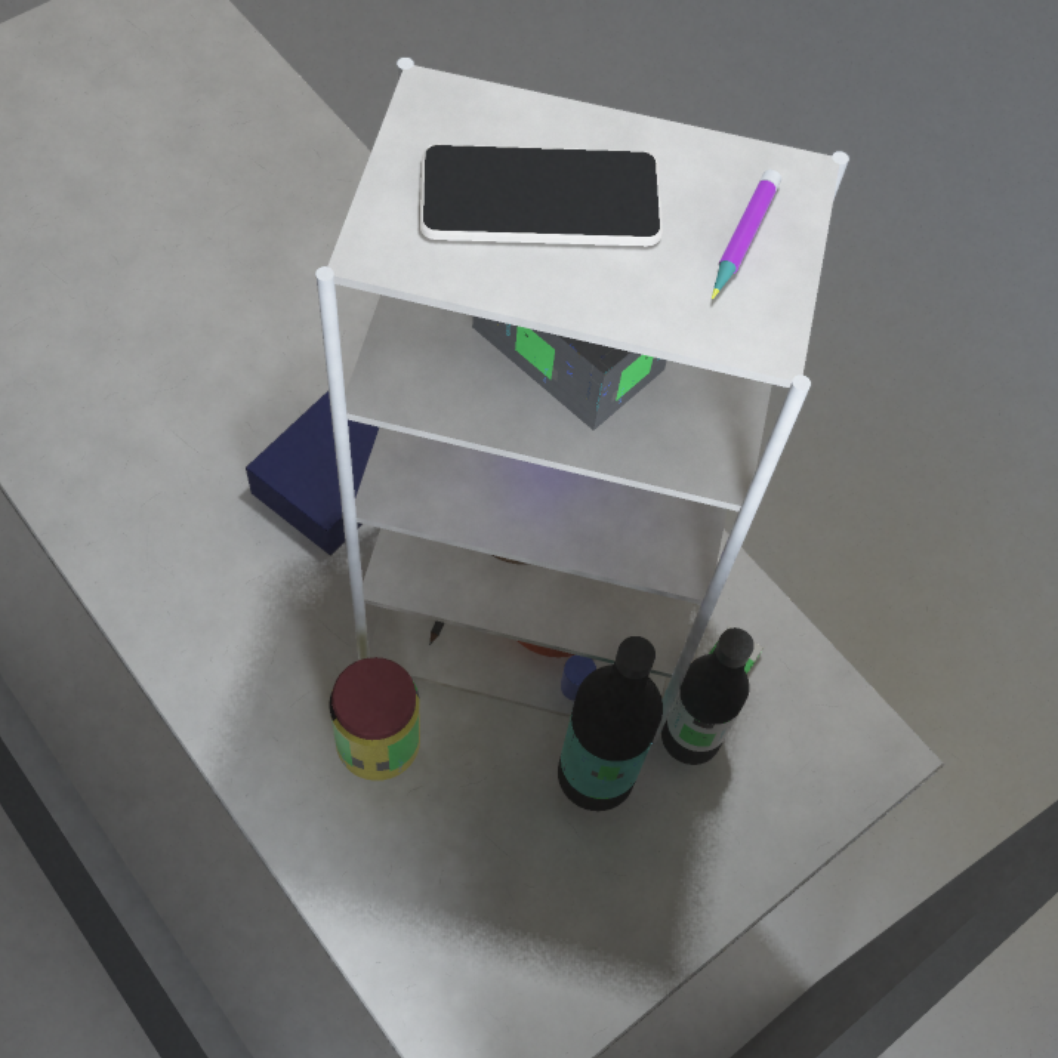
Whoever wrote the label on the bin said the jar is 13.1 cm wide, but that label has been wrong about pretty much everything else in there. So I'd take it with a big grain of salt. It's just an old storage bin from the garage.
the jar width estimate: 7.8 cm
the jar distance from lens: 126.4 cm
